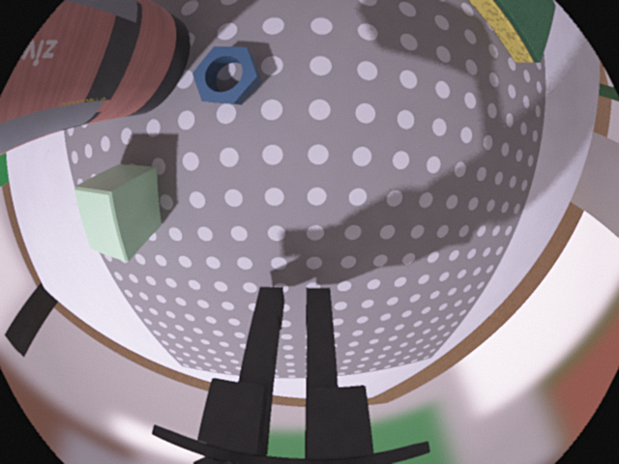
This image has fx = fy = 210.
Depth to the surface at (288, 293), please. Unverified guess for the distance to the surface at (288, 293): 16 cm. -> 14.5 cm
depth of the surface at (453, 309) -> 18 cm
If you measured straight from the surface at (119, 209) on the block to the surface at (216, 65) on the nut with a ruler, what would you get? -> 7.7 cm
